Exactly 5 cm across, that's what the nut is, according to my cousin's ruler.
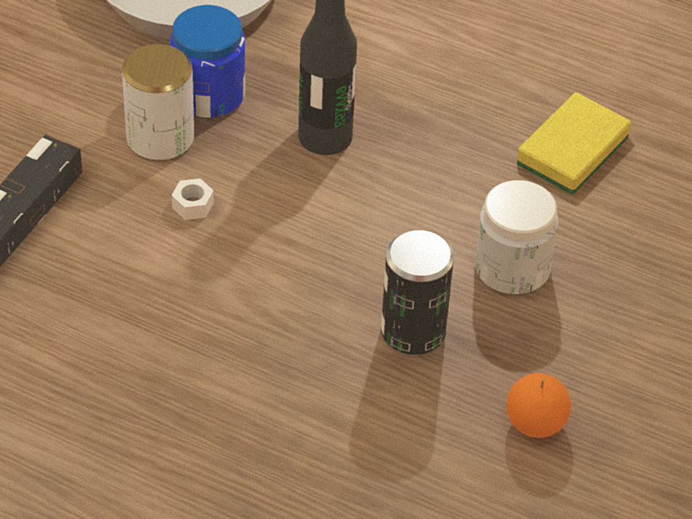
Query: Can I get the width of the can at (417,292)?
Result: 8 cm
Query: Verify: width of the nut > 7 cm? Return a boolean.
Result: False
